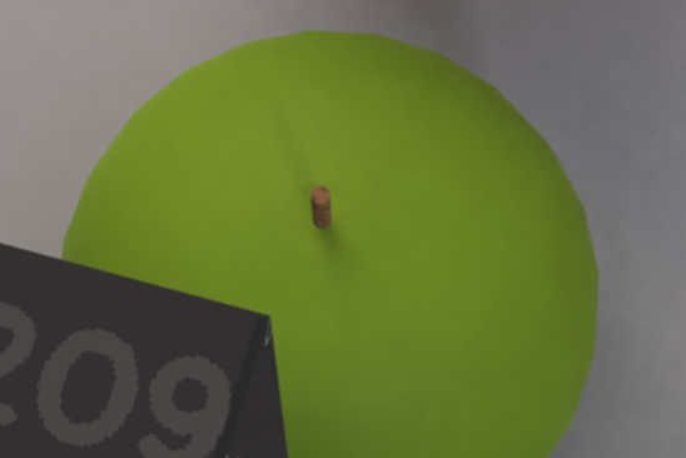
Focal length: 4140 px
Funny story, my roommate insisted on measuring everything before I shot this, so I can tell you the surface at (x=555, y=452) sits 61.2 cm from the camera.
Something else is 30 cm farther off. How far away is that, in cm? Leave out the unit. 91.2
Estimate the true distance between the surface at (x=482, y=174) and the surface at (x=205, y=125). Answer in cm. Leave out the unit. 3.8
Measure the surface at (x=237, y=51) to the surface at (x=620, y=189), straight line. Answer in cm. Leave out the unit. 7.7
